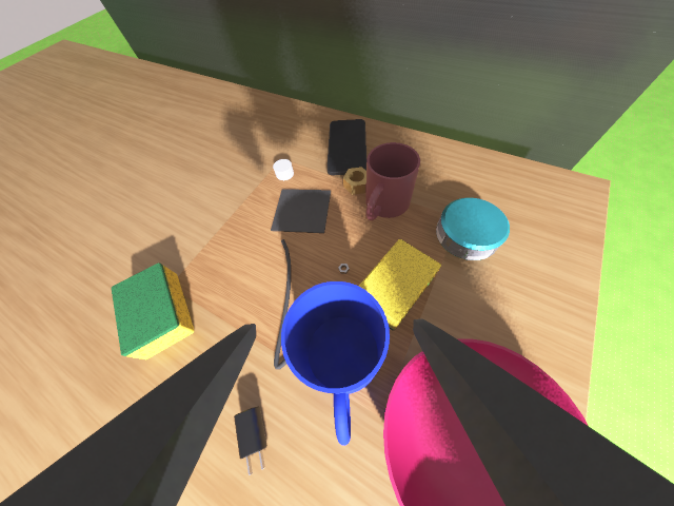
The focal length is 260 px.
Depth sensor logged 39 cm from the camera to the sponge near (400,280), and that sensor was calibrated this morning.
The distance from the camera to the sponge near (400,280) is 39 cm.
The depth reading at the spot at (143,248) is 52.3 cm.
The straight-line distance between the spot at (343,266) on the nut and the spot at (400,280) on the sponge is 11.2 cm.
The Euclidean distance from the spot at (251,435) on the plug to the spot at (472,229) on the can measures 44.5 cm.
